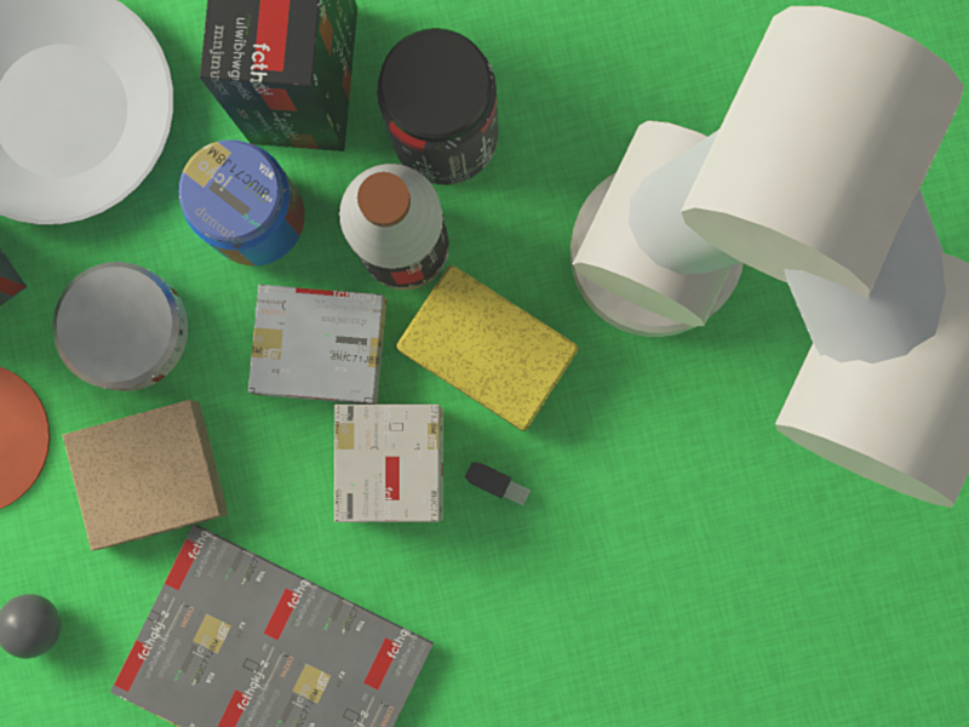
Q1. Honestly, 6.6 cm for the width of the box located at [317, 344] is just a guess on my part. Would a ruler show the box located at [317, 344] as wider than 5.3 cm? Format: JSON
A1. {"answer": true}

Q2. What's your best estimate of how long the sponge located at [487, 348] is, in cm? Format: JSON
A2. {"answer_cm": 10.1}

